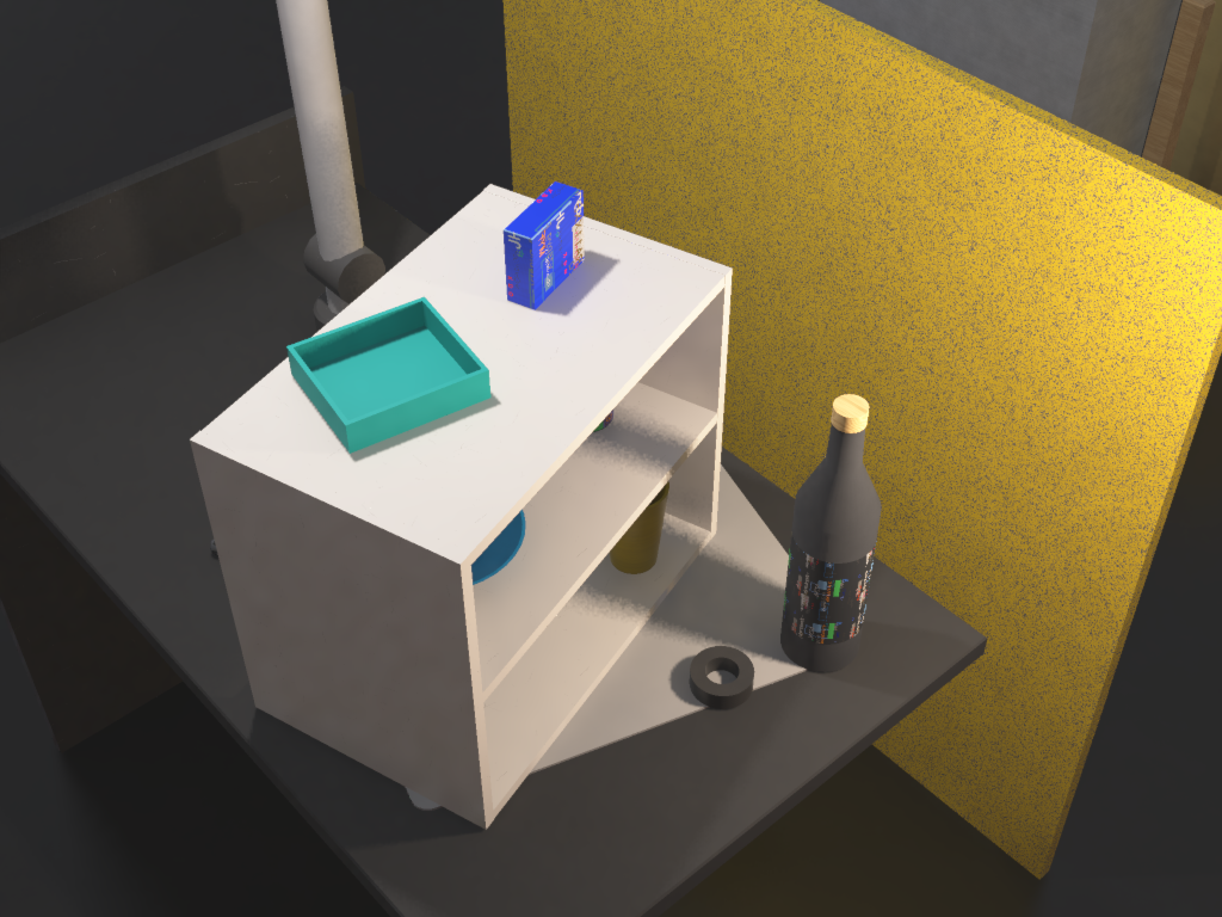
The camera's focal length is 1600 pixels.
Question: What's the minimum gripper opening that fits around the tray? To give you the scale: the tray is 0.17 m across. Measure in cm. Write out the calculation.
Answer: Real span = 17.0 cm, as given
Answer: 17.0 cm
